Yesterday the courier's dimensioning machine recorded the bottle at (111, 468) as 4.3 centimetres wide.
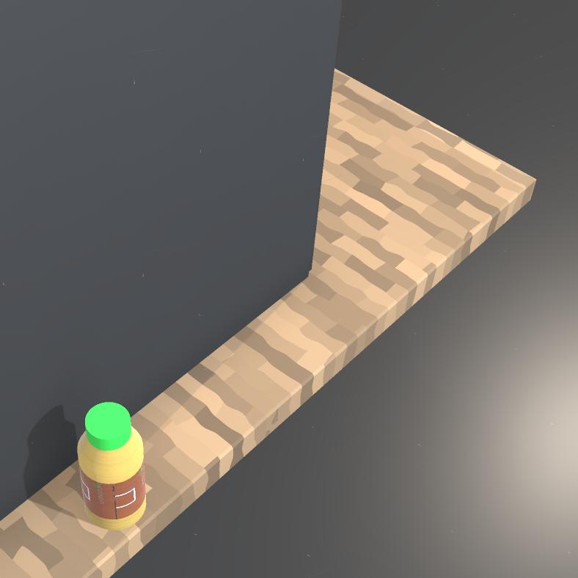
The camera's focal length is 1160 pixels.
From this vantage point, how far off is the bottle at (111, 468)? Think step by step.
Real size ≈ 4.3 cm (as stated)
Edges: (79, 469), (144, 463)
Size in the image = √((144 - 79)² + (469 - 463)²) = 65 px
Depth = focal length · real size / size in the image = 1160 · 4.3 / 65 = 76.7 cm
